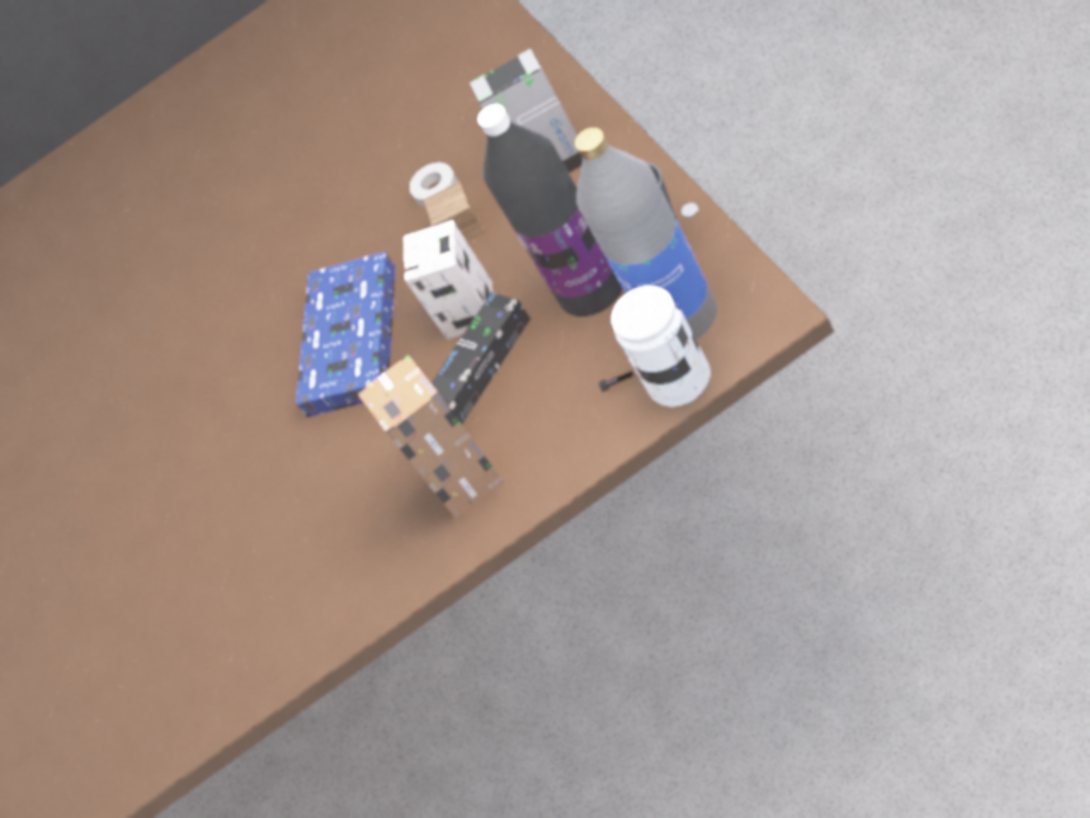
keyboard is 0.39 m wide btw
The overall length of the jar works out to 0.15 m.
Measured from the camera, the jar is 1.86 m away.
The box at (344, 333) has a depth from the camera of 2.18 m.
